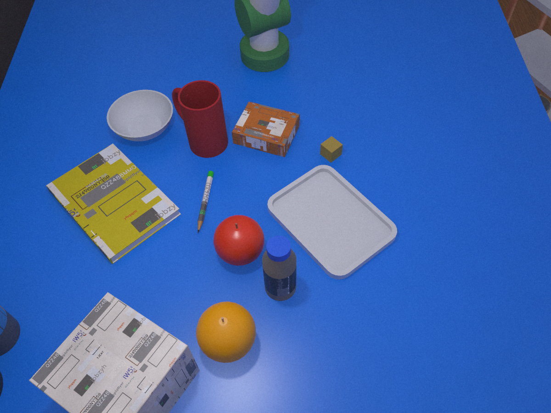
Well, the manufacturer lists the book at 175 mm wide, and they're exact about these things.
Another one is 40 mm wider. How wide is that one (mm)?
215 mm

